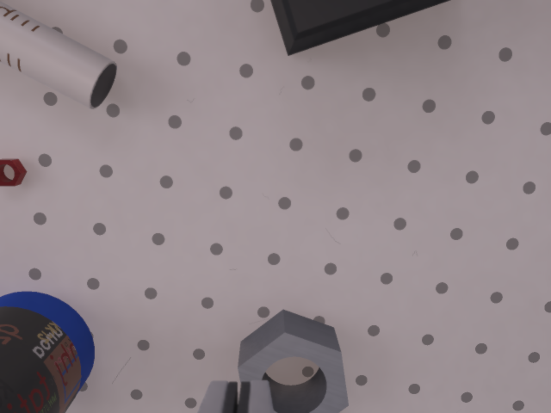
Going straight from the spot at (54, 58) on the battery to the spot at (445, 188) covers 14.5cm.
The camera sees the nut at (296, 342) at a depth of 17.5cm.
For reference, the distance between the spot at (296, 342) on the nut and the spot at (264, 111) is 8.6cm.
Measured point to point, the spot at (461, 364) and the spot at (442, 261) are 4.6cm apart.
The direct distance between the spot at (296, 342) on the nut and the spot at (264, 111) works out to 8.6cm.
